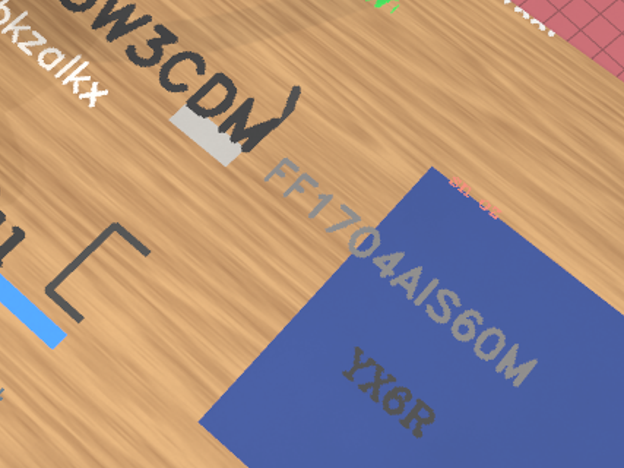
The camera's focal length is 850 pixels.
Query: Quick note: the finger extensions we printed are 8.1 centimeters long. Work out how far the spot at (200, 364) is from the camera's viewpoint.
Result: Approx. 21.6 centimeters
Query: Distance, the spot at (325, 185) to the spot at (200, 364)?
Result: Approx. 6.1 centimeters
